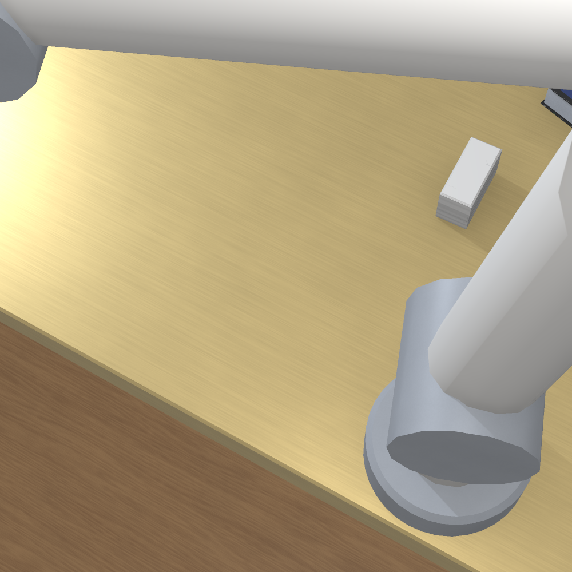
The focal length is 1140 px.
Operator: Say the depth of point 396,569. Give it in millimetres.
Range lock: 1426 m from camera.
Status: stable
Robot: It looks closer to 1426 mm, so I'd double-check that 1426 m.
